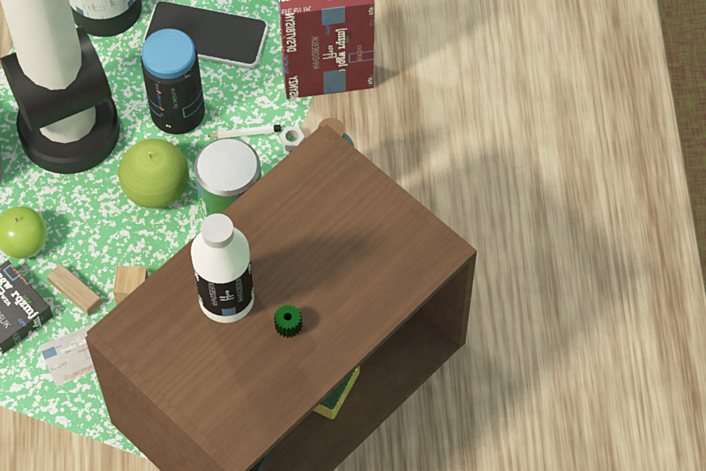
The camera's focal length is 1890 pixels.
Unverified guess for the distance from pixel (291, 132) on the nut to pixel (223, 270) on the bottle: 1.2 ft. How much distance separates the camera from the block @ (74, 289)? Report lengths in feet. 7
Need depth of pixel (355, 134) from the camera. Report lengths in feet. 7.4
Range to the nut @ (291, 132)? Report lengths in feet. 7.4
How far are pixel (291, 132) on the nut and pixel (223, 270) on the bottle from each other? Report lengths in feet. 1.6
